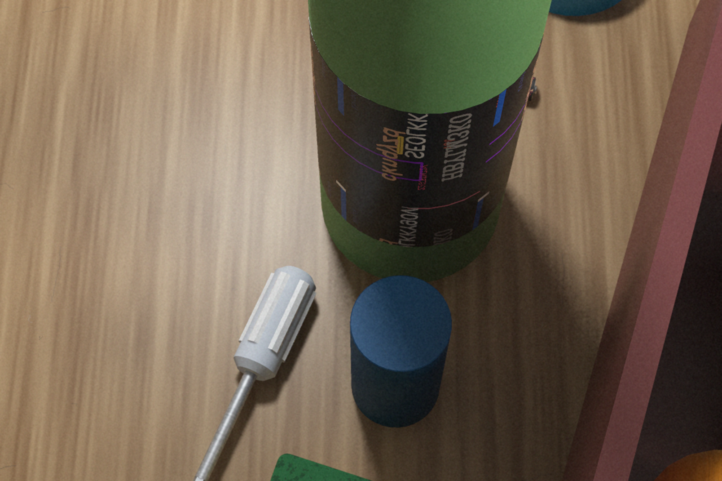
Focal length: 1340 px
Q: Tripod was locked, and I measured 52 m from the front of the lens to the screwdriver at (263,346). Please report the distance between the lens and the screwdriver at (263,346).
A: Roughly 52.4 centimeters. The 52 m figure must have the wrong number or unit.
